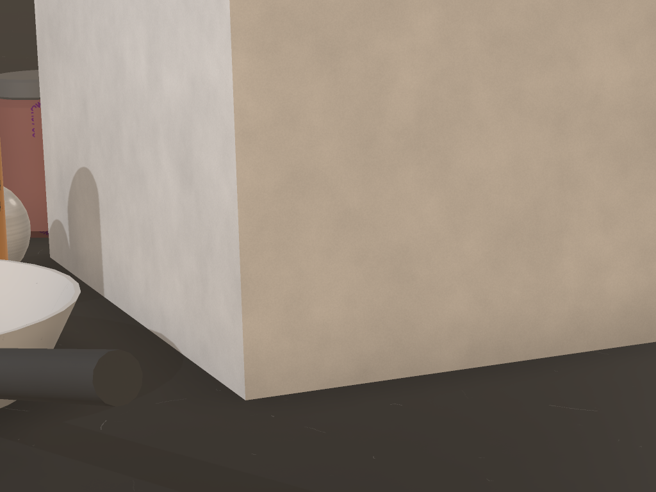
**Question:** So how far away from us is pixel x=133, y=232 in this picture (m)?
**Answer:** 1.042 meters

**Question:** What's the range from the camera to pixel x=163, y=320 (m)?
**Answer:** 1.003 meters

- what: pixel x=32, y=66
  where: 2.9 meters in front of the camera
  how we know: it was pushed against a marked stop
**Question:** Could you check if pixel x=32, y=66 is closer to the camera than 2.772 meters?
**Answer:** No

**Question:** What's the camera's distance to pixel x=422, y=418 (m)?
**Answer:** 0.929 meters

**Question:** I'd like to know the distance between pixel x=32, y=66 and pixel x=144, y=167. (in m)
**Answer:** 1.848 meters

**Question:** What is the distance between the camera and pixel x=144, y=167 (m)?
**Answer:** 1.105 meters

